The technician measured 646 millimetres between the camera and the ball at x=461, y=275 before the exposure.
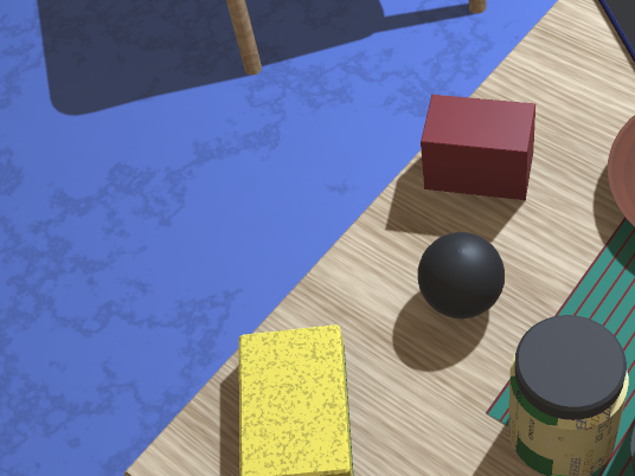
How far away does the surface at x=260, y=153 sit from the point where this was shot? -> 1478 millimetres.
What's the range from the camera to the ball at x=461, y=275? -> 646 millimetres.
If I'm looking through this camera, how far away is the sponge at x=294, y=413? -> 633 millimetres.
